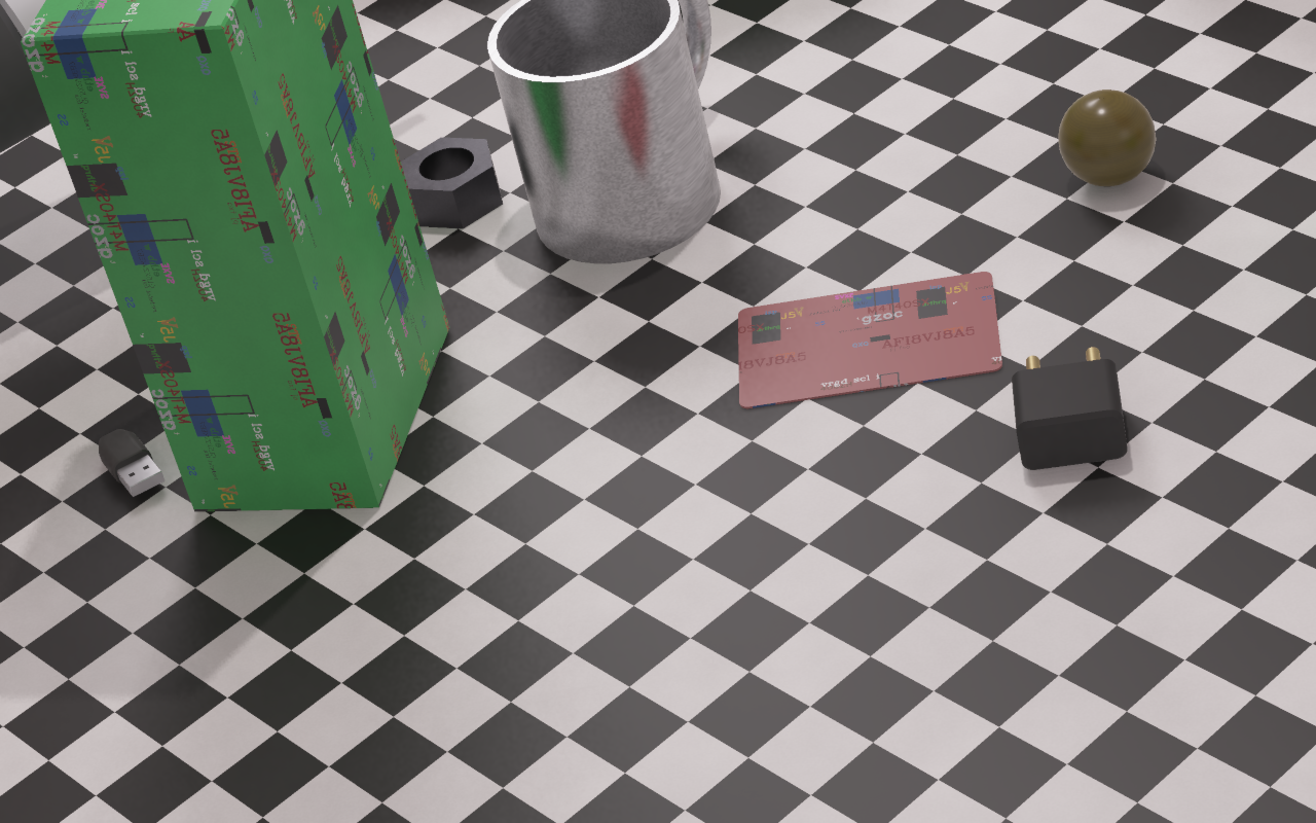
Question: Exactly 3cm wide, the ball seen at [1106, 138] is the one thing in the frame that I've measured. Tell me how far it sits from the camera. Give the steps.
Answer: Real size = 3.0 cm (given)
Endpoints: (1058, 137), (1155, 137)
Apparent size = 1155 − 1058 = 97 px
Focal length ≈ 3340 px
Depth = focal length × real size / apparent size = 3340 × 3.0 / 97 = 103.3 cm
